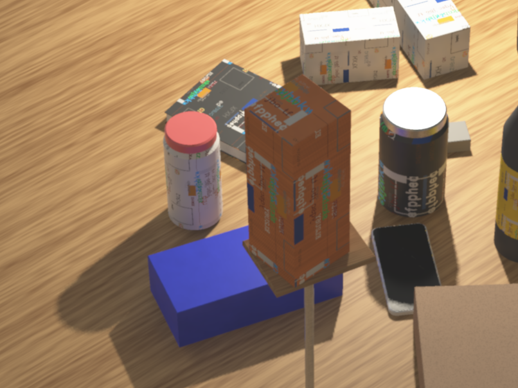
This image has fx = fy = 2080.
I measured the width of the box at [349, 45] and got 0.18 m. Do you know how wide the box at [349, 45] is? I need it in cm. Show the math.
Physical size ~ 18.0 cm (given)
Answer: 18.0 cm
